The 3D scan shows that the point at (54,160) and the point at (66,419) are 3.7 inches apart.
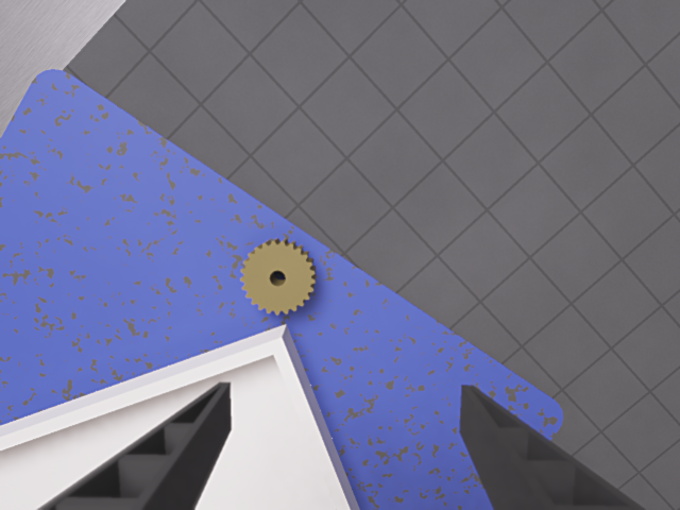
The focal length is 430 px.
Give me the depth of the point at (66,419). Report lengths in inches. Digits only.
6.1
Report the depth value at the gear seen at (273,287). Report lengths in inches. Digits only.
6
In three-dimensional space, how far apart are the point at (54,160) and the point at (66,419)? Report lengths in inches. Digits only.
3.7
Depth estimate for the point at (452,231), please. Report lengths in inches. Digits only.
6.4
